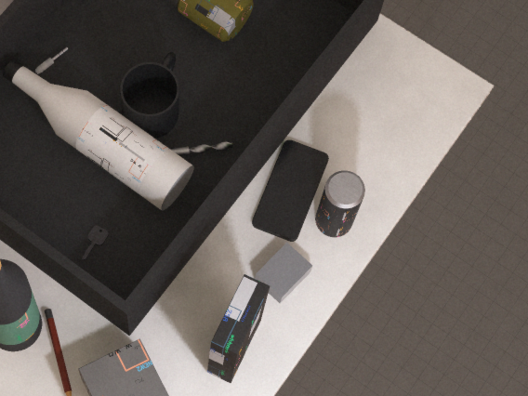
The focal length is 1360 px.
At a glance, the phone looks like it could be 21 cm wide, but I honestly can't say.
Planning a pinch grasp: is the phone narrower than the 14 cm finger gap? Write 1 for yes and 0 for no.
1

